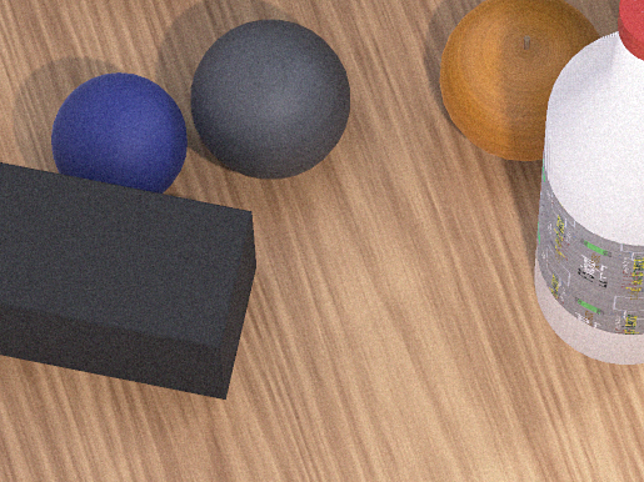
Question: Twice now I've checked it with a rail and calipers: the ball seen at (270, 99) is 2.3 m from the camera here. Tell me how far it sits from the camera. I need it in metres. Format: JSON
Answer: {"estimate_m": 2.3}

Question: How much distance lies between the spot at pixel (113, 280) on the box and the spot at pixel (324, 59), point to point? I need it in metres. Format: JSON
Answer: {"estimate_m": 0.15}

